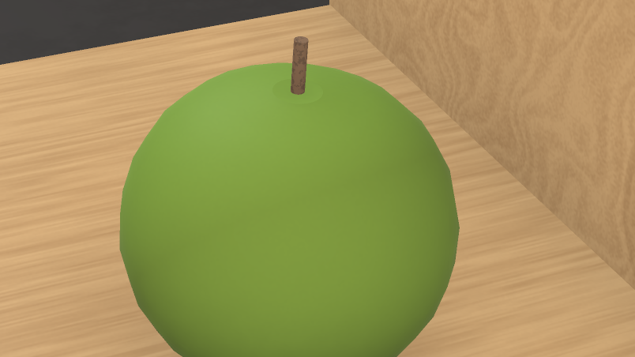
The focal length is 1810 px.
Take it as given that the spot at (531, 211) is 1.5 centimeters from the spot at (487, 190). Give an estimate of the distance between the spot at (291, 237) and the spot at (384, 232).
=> ~2.1 centimeters
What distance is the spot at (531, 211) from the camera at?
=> ~51.1 centimeters
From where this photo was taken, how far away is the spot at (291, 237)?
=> ~39.1 centimeters
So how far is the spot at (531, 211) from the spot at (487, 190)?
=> 1.5 centimeters
